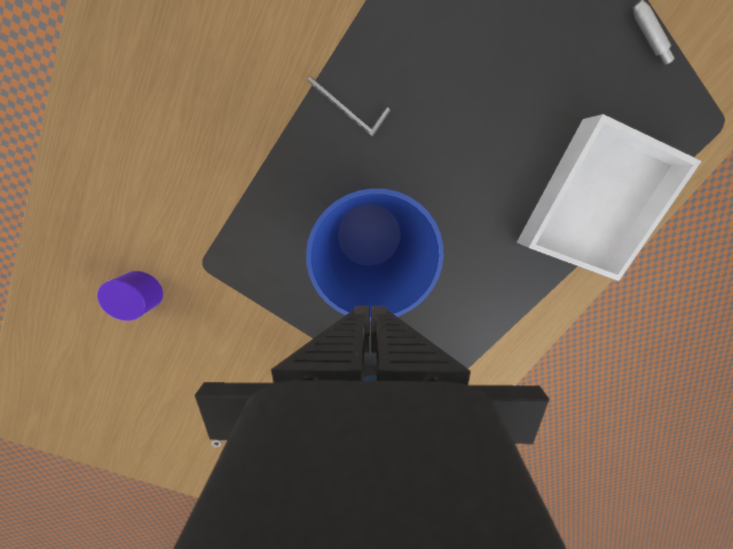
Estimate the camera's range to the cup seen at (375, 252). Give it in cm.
25.8 centimeters.

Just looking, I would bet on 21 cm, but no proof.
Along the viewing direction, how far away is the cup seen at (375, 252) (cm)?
25.8 centimeters.

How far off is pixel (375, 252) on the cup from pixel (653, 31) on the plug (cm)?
26.6 centimeters.

